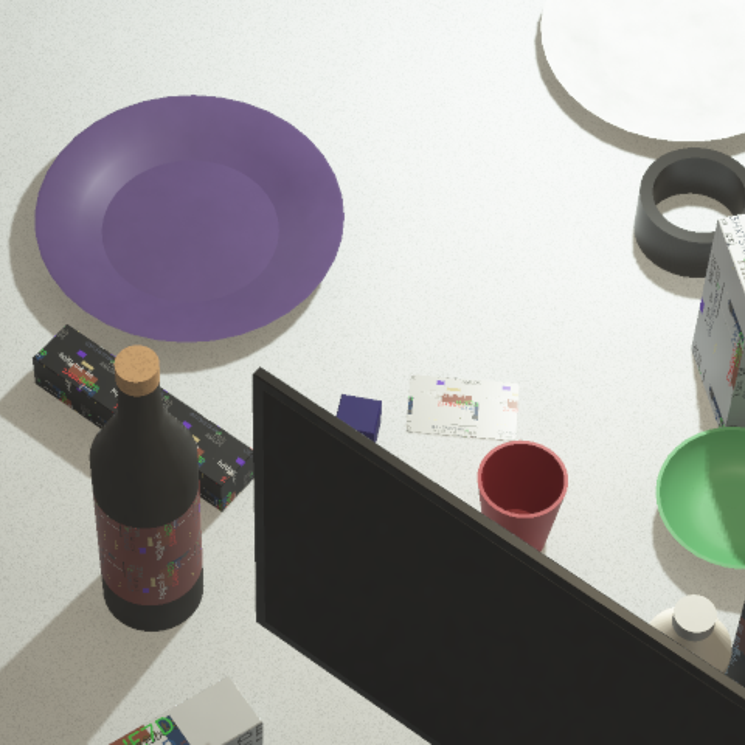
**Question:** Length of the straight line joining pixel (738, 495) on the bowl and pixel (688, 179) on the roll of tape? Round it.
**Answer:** 1 foot

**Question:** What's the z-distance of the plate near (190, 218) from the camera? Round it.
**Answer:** 8 feet

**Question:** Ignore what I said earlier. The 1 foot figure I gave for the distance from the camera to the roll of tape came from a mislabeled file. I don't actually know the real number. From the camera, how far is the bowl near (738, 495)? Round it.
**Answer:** 7 feet

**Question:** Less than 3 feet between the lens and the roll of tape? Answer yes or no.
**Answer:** no

